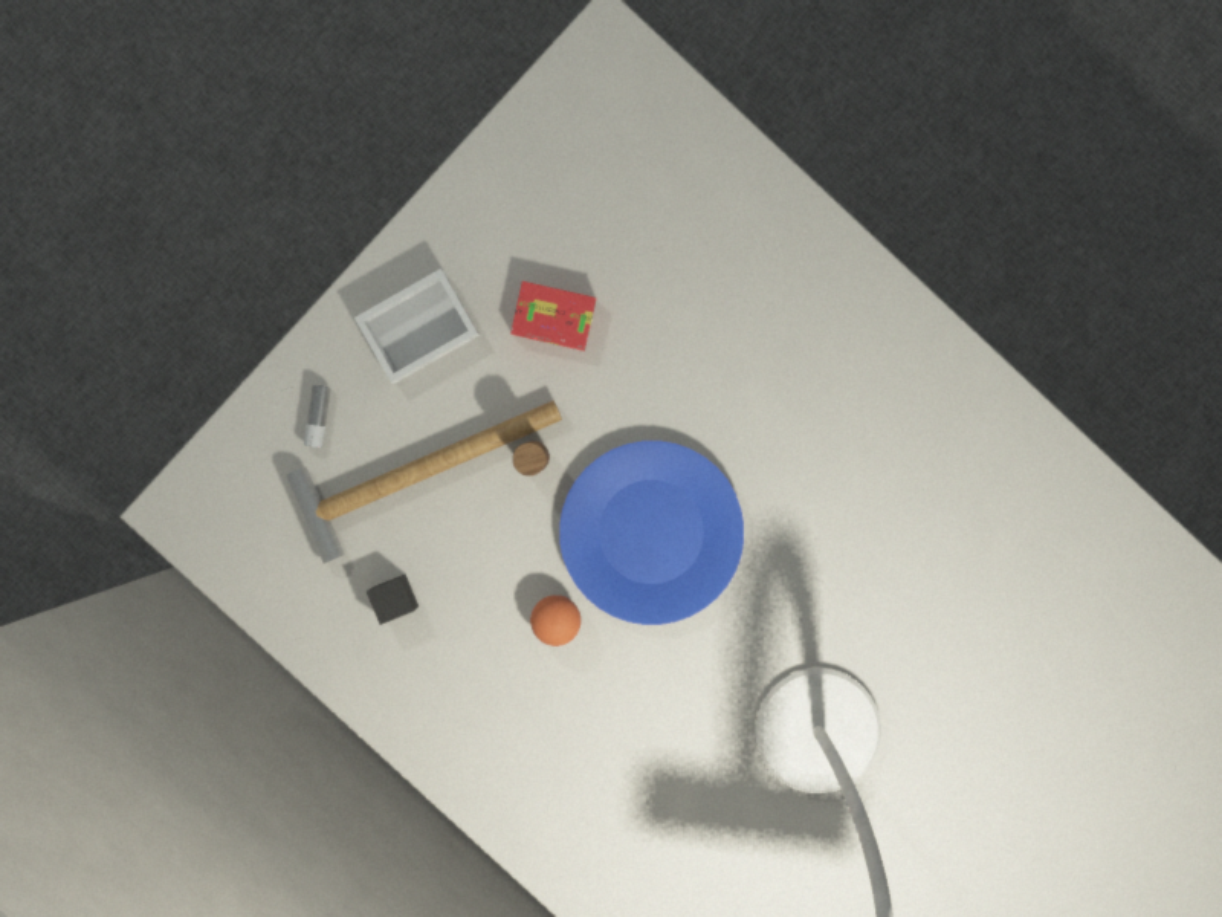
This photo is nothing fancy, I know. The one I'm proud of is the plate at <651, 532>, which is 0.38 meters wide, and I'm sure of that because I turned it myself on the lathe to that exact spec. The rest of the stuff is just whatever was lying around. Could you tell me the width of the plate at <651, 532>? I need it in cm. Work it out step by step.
Physical size = 38.0 cm (given)
There's nothing to calculate: the width is 38.0 cm.
